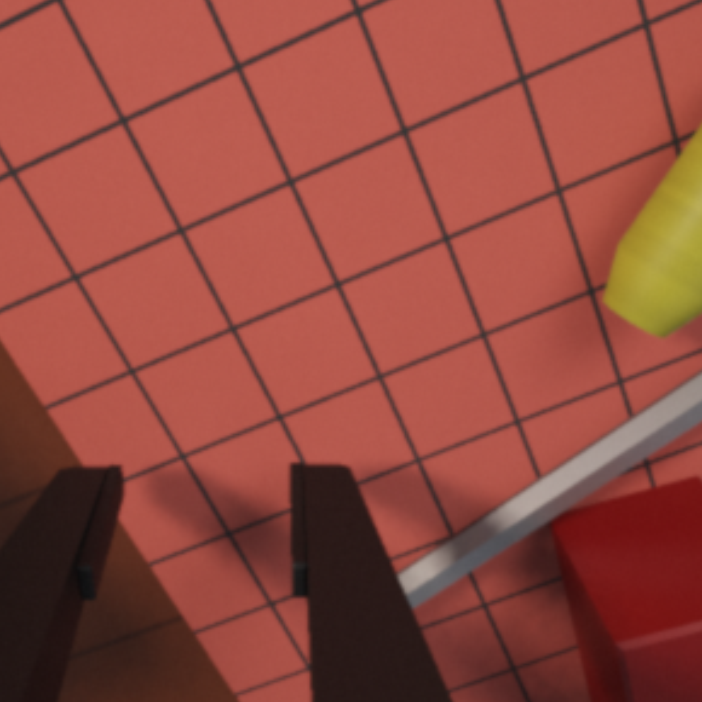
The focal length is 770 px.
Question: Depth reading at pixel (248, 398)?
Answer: 0.109 m

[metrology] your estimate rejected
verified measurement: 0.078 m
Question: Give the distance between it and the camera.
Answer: 0.078 m

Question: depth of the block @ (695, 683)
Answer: 0.076 m

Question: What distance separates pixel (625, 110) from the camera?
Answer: 0.069 m

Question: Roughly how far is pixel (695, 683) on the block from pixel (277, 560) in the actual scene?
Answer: 0.042 m

